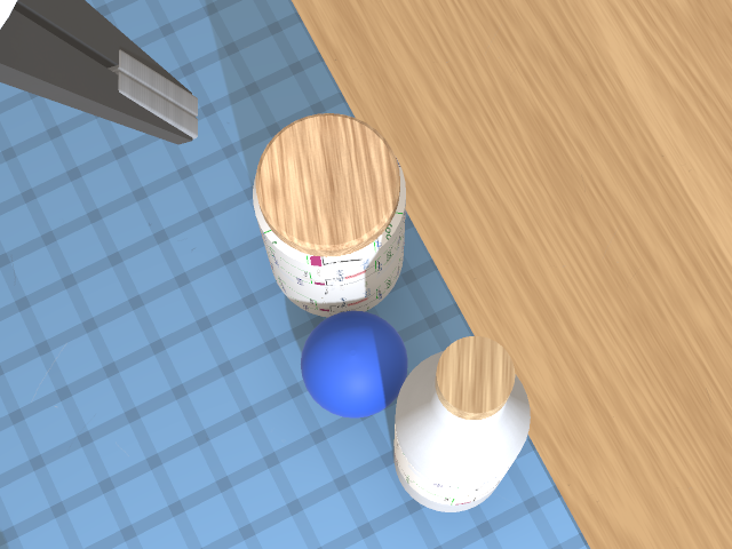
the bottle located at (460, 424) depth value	22.3 inches.
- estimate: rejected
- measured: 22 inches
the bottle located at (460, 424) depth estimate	22 inches.
